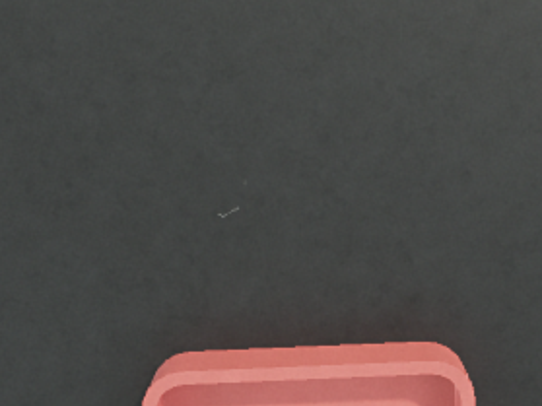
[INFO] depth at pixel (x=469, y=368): 22 centimetres.
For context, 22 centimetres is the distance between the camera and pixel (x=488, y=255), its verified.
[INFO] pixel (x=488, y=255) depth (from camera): 22 centimetres.
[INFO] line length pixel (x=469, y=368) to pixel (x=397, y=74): 9 centimetres.
